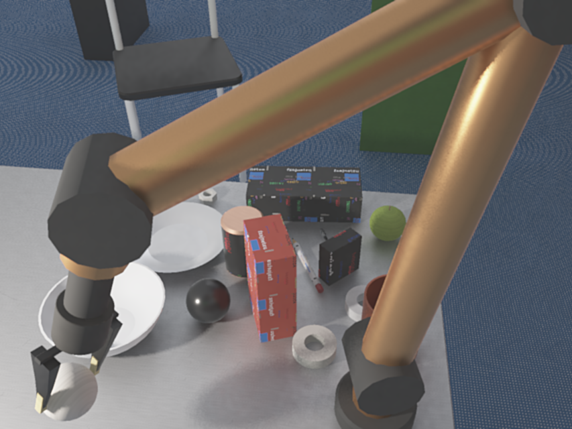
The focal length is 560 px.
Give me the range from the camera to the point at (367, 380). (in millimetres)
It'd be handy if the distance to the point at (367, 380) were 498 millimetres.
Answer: 661 millimetres
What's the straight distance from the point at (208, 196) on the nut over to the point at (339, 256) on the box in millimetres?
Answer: 337 millimetres
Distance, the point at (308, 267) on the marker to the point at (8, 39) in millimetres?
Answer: 3261 millimetres
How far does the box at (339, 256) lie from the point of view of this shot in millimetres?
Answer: 935 millimetres
